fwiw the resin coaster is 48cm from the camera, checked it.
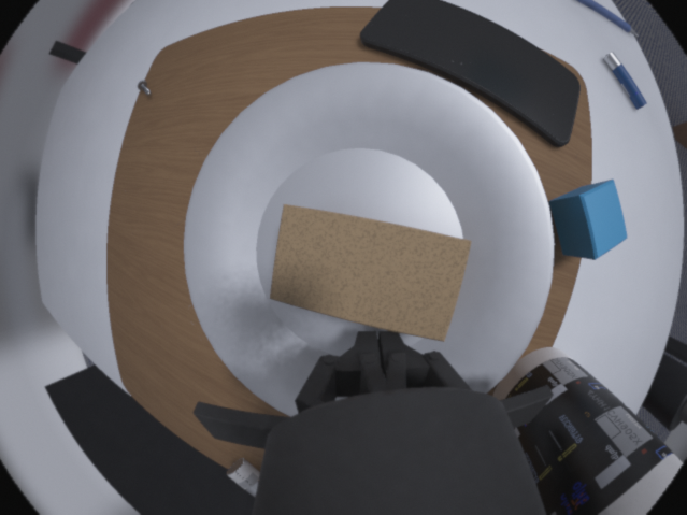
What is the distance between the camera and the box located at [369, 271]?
9.2cm
